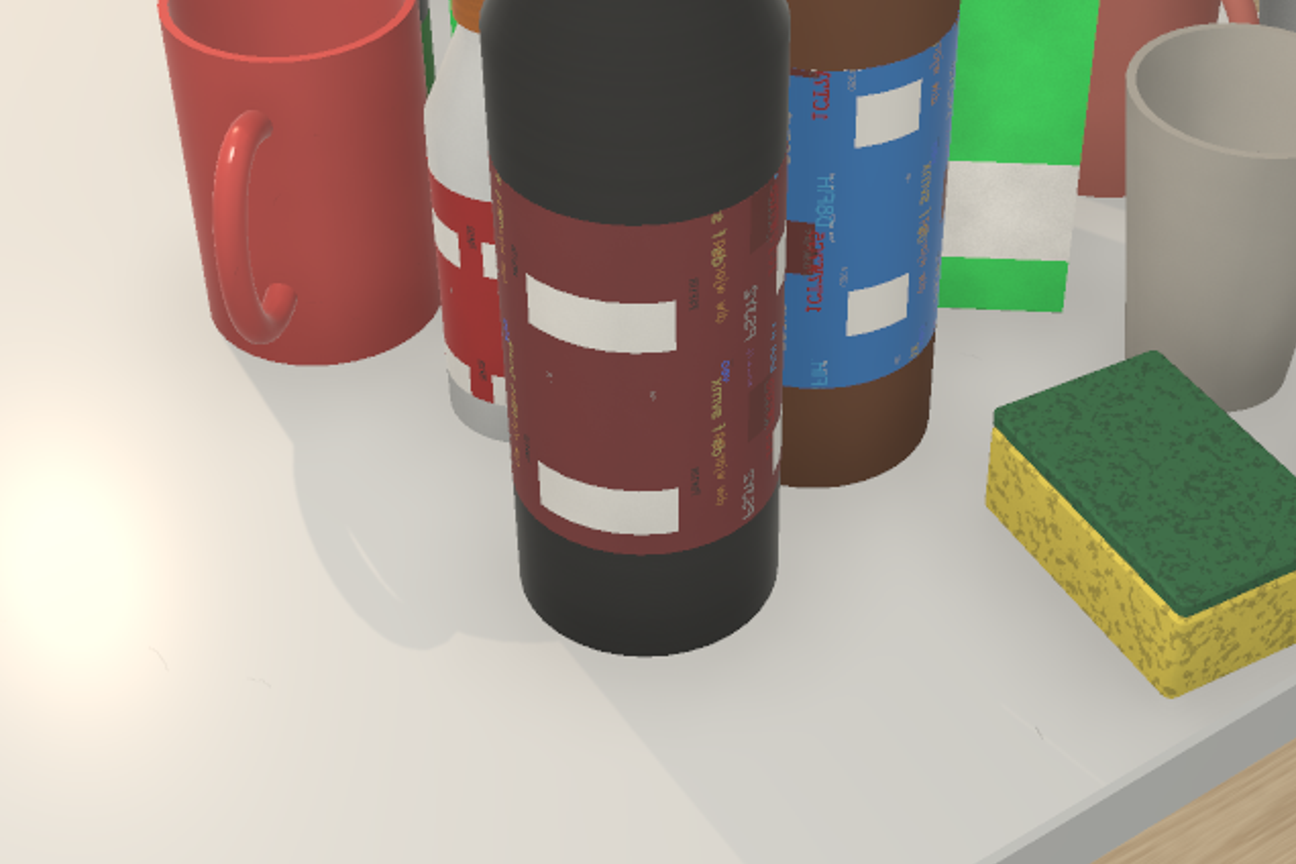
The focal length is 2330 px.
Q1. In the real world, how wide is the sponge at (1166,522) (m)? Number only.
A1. 0.07

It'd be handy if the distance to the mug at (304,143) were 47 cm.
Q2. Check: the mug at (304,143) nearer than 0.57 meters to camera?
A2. no

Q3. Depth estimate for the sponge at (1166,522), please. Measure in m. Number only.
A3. 0.651

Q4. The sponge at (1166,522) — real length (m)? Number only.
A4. 0.101

